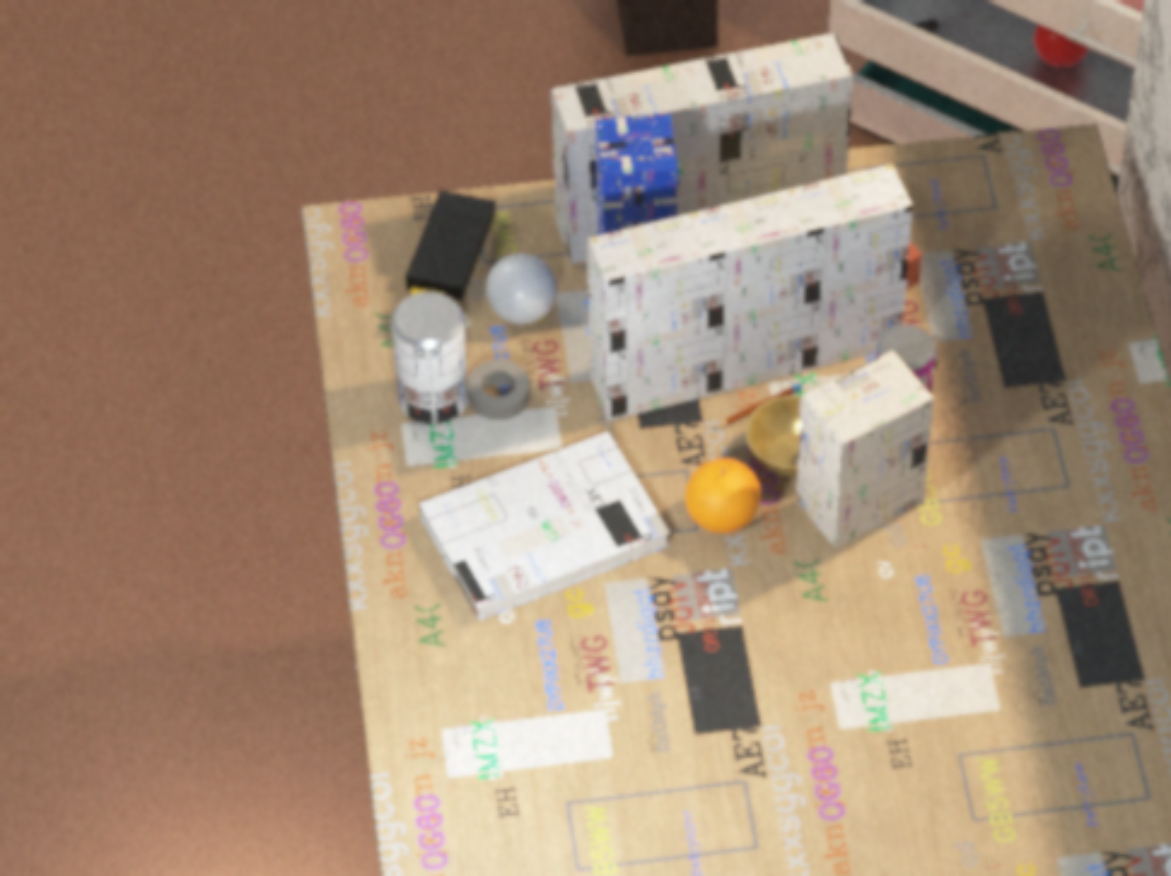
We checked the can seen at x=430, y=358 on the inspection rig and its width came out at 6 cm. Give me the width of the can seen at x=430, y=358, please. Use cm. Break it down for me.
Actual size = 6.0 cm, as given
No estimate is needed, so the answer is 6.0 cm.
